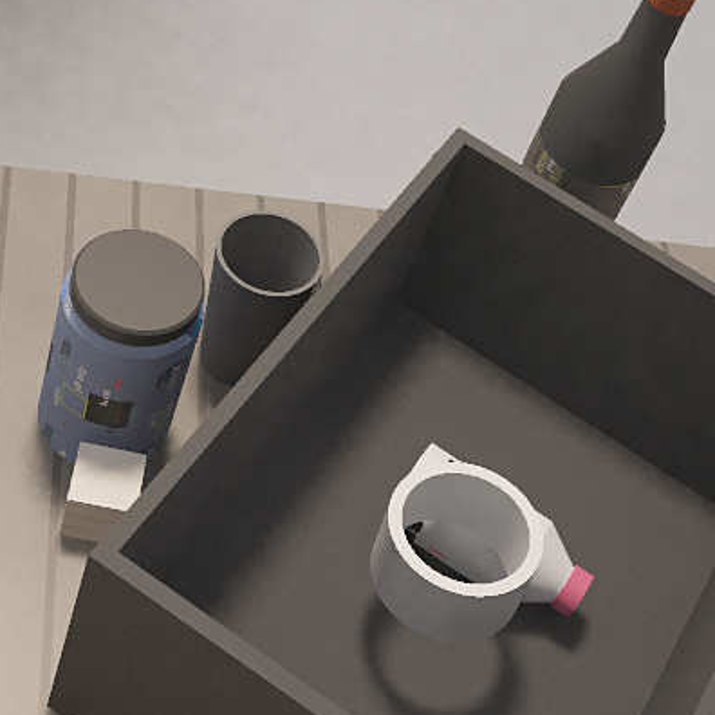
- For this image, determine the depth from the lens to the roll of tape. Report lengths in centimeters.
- ~100.2 centimetres
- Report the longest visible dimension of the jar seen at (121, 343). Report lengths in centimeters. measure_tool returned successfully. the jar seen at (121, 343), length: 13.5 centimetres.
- 13.5 centimetres
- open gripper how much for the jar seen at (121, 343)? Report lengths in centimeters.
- ~8.1 centimetres
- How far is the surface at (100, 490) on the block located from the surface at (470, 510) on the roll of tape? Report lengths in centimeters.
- ~22.1 centimetres
